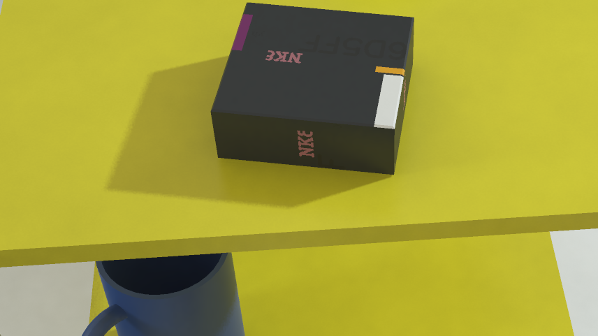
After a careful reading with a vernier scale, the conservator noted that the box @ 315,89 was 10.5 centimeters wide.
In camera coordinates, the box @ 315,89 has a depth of 62.9 centimeters.
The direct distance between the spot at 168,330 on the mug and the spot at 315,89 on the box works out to 25.8 centimeters.
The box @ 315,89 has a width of 10.5 centimeters.
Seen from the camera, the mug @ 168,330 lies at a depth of 80.3 centimeters.
